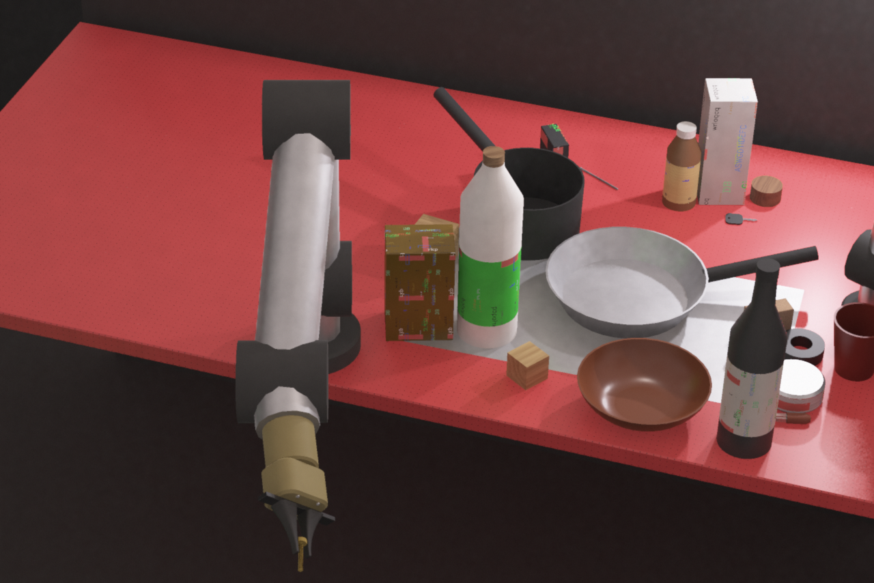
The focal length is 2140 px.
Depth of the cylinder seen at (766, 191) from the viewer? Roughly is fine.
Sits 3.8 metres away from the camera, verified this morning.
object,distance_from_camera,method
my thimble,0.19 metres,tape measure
That's 3.8 metres.
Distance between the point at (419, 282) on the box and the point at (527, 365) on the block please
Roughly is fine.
Straight line: 0.2 metres.
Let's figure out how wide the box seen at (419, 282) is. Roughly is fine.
0.1 metres
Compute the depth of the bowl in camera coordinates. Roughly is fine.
It's 3.4 metres away.
